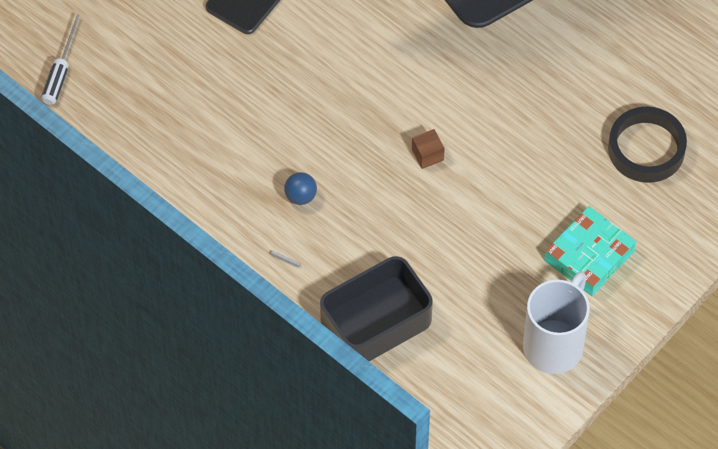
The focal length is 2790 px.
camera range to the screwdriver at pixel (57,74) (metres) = 3.46
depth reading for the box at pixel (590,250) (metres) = 3.33
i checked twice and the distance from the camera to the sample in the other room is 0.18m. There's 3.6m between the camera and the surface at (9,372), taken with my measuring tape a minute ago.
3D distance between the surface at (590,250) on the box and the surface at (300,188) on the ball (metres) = 0.36
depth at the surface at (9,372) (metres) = 3.6
